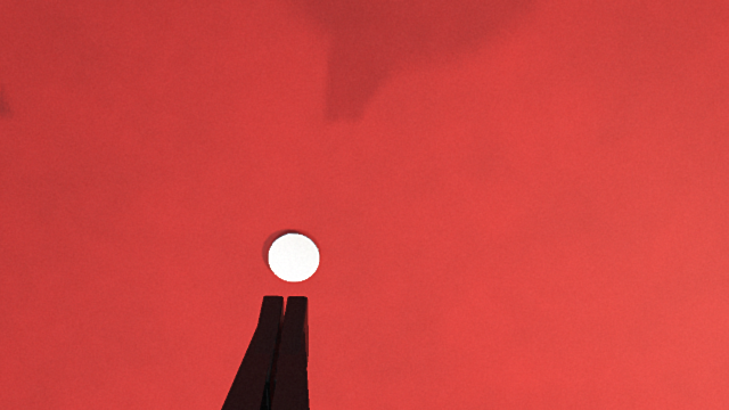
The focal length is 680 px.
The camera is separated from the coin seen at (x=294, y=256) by 0.24m.
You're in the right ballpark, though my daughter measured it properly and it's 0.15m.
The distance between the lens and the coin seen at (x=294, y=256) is 0.15m.
